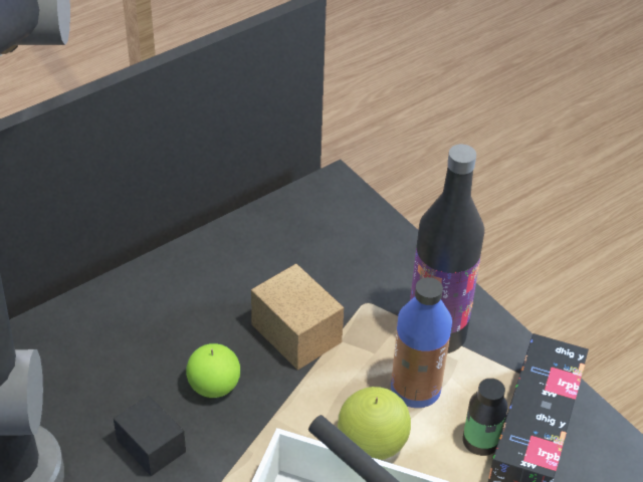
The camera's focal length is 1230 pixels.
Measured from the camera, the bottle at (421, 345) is 1.38 m away.
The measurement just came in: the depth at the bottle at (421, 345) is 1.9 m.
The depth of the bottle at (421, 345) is 1.9 m.
